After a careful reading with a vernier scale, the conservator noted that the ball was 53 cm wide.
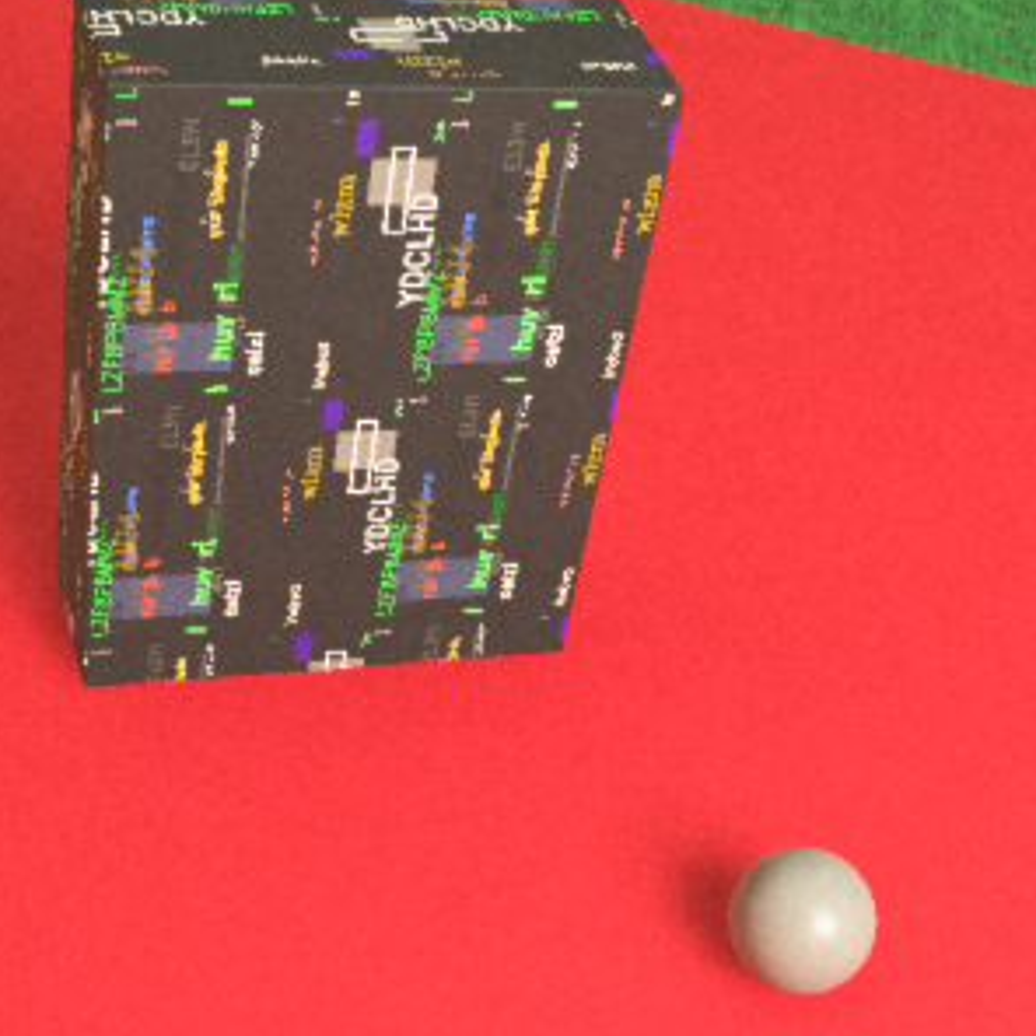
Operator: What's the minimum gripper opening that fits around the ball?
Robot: It looks closer to 4.1 cm, so I'd double-check that 53 cm.
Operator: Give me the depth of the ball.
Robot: Approx. 64.2 cm.
